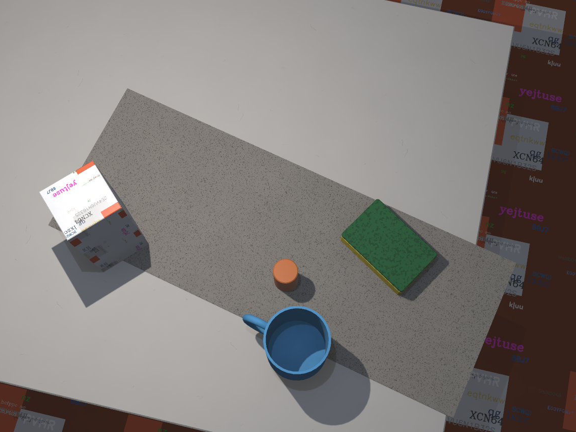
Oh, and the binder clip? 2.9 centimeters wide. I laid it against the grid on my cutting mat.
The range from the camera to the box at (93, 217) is 93.6 centimeters.
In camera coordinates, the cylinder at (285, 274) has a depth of 104 centimeters.
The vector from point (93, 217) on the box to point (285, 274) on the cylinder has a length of 25.9 centimeters.
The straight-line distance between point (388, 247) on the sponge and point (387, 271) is 3.4 centimeters.
